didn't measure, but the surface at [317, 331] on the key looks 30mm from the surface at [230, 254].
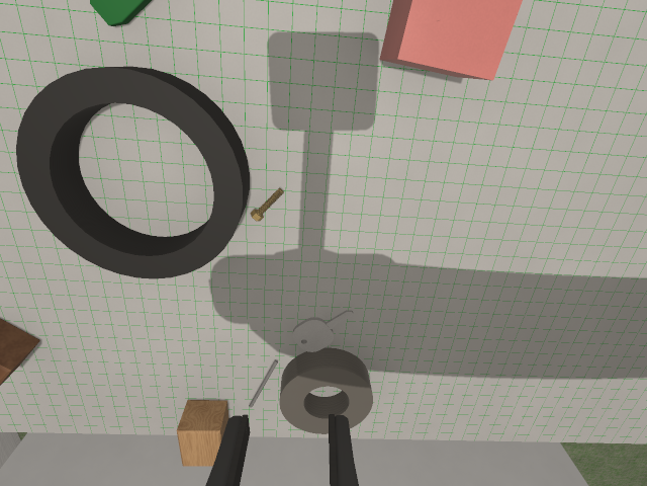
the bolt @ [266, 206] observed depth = 203mm
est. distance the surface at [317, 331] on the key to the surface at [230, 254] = 79mm
